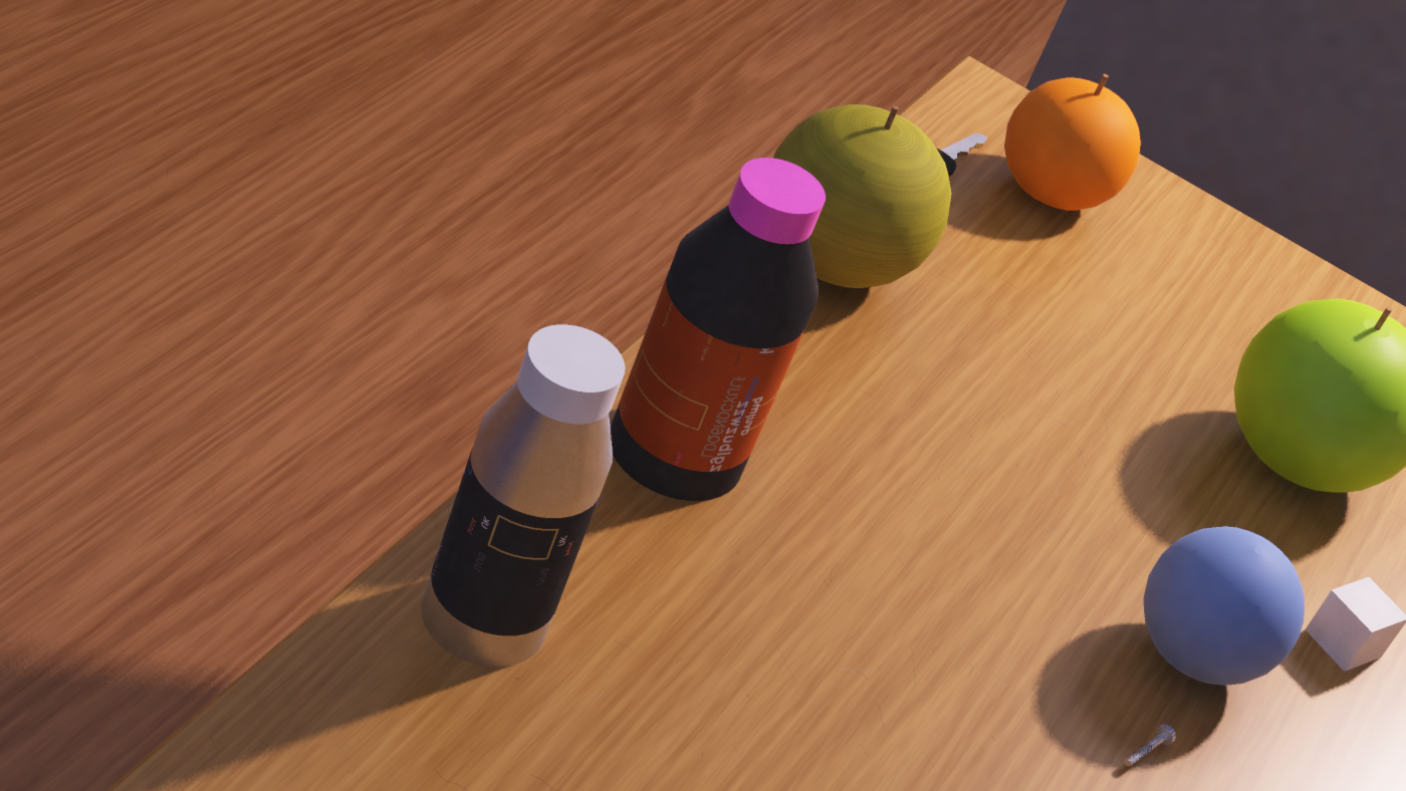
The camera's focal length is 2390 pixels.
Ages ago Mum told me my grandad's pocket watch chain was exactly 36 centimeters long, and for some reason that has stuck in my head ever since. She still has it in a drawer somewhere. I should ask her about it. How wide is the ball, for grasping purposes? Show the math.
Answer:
Depth ≈ 84.7 cm
Edge pixels: (1144, 605), (1304, 605)
Size in the image = 1304 - 1144 = 160 px
Real size = depth × size in the image / focal length = 84.7 × 160 / 2390 = 5.7 cm
